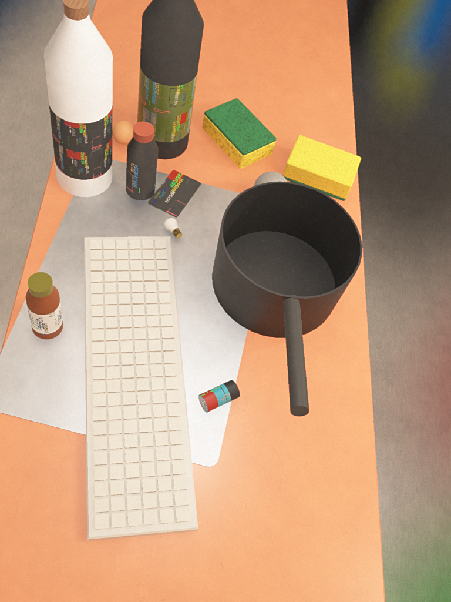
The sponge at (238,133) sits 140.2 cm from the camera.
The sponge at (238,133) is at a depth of 140.2 cm.
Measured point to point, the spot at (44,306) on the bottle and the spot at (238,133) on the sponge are 59.9 cm apart.
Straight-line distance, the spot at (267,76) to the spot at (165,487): 102.7 cm.
